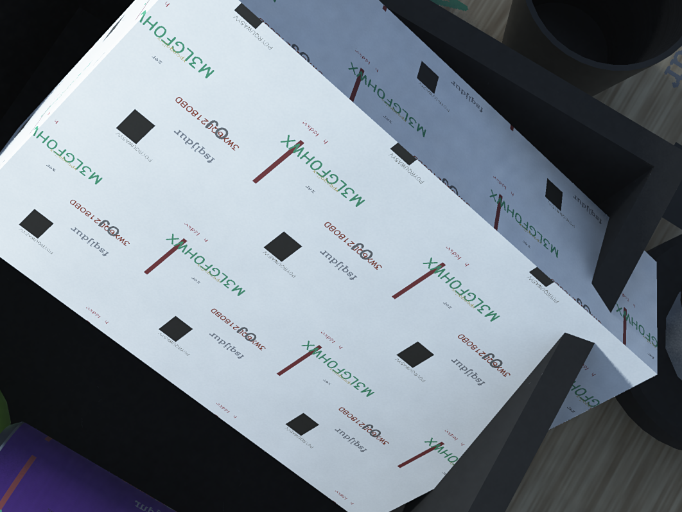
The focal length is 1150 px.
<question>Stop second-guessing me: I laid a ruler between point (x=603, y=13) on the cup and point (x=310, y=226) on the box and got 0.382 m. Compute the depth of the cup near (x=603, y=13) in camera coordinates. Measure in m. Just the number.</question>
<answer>0.764</answer>
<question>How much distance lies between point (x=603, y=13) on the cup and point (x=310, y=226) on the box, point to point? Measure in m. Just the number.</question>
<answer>0.382</answer>
